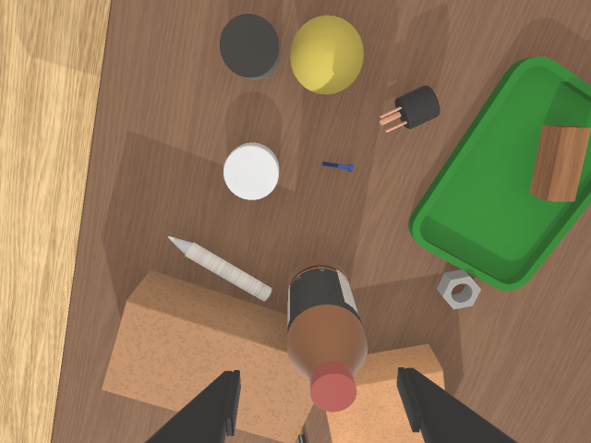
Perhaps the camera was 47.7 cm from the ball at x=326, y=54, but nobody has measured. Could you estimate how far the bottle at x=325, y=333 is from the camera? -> Approximately 28.9 cm.
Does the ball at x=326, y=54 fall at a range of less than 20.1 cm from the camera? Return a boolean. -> False
